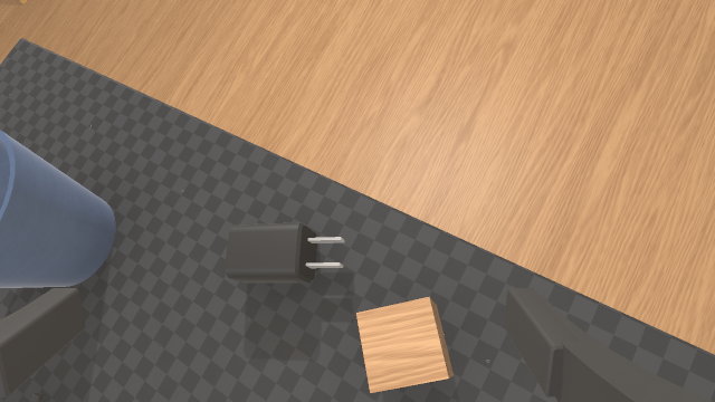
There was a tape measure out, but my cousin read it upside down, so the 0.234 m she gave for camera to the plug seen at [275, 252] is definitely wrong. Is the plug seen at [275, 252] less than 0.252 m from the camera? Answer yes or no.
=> yes
